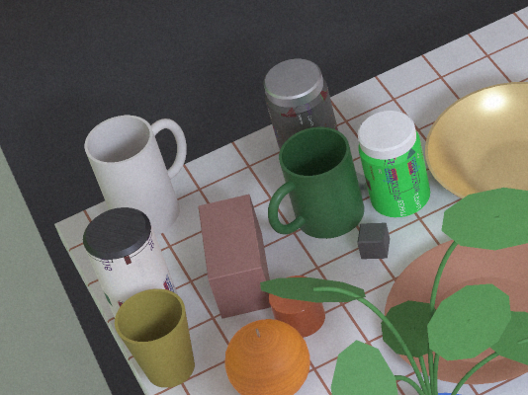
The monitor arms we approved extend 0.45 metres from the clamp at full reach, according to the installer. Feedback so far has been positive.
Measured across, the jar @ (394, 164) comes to 0.06 metres.
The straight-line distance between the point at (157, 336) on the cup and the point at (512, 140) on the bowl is 0.42 metres.
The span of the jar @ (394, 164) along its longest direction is 0.11 metres.
